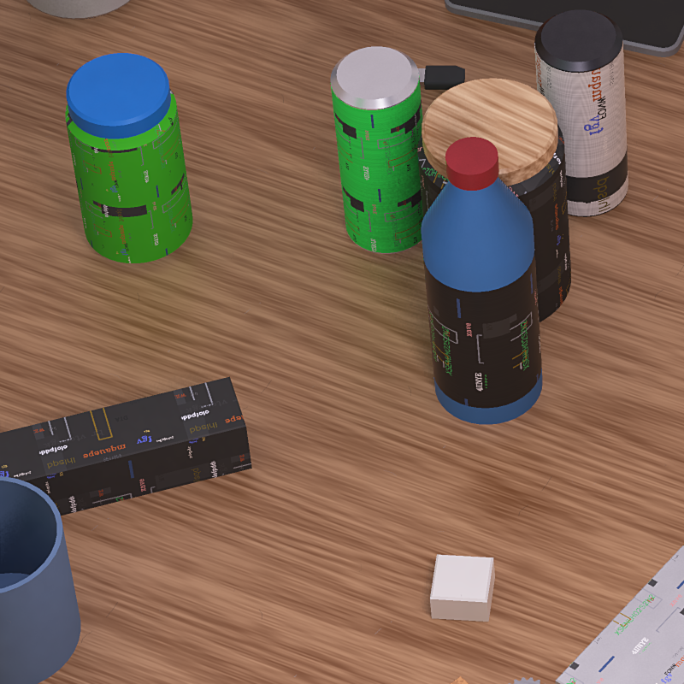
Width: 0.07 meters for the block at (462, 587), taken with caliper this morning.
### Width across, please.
0.07 meters

